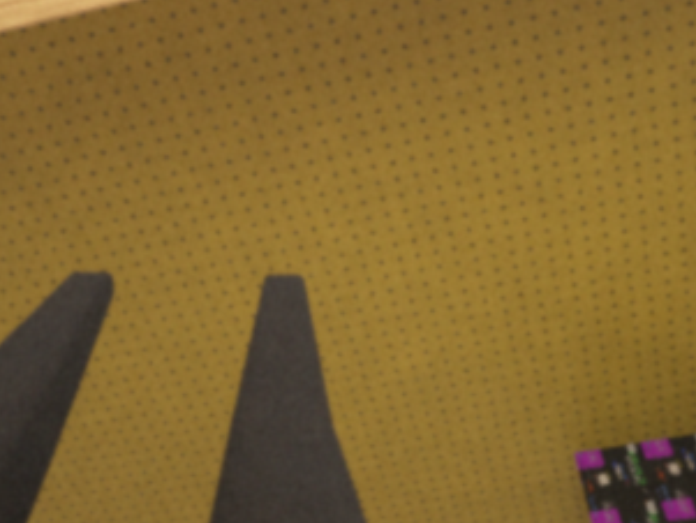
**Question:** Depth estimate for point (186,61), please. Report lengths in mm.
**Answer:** 1104 millimeters

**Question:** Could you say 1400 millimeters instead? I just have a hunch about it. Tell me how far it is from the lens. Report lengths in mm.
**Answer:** 1104 millimeters

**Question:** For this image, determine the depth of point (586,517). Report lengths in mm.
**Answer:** 1690 millimeters

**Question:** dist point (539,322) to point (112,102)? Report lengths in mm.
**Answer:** 784 millimeters

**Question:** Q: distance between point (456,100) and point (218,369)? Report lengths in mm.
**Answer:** 664 millimeters

